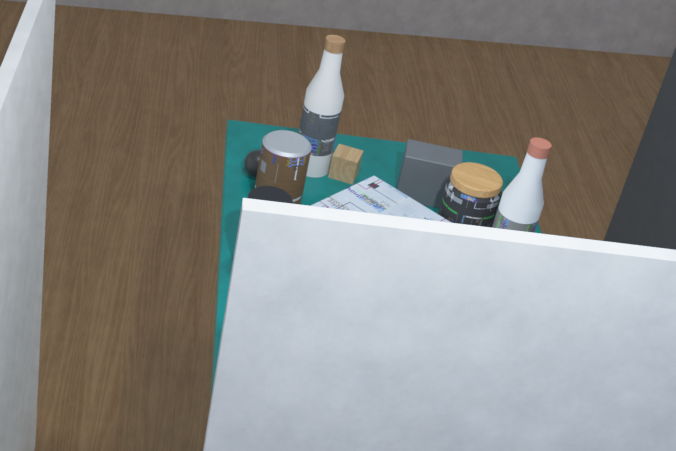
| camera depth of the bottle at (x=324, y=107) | 1.81 m. |
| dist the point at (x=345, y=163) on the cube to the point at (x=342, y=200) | 0.16 m. |
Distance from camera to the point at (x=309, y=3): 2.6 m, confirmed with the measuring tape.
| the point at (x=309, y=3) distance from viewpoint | 2.6 m. |
